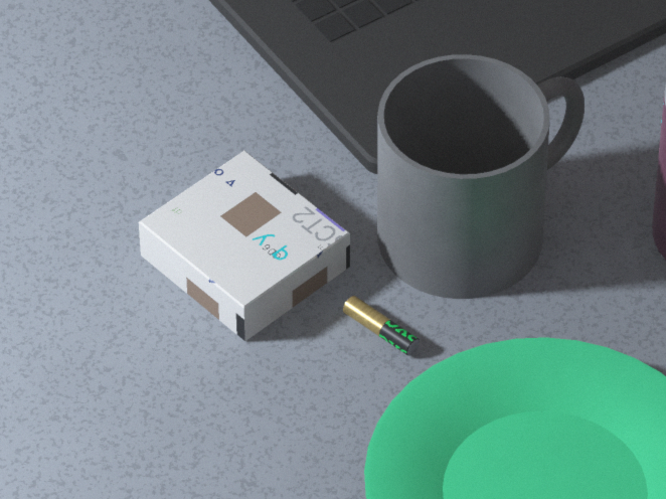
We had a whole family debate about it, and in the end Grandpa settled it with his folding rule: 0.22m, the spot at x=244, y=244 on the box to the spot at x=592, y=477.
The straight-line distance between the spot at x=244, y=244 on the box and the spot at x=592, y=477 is 0.22m.
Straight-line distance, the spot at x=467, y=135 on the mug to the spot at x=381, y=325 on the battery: 0.12m.
